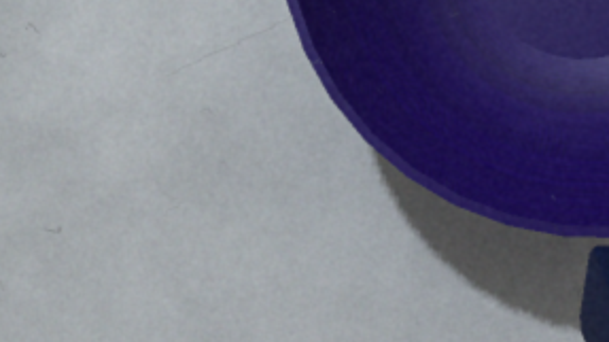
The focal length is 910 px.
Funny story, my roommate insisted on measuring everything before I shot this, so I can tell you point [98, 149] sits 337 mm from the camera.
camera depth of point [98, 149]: 337 mm.
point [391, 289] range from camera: 312 mm.
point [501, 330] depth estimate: 304 mm.
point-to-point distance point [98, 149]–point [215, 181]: 46 mm.
